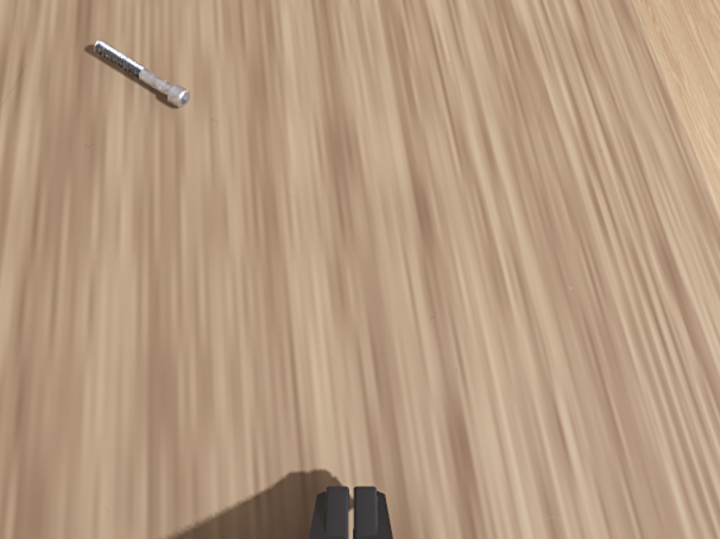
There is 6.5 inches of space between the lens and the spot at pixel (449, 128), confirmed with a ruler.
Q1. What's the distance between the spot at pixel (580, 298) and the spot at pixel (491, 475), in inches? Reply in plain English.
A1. It comes to 2.4 inches.

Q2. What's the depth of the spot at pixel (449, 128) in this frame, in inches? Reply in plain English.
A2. According to the information above, 6.5 inches.

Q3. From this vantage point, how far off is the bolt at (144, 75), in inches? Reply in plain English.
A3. The depth is 5.6 inches.

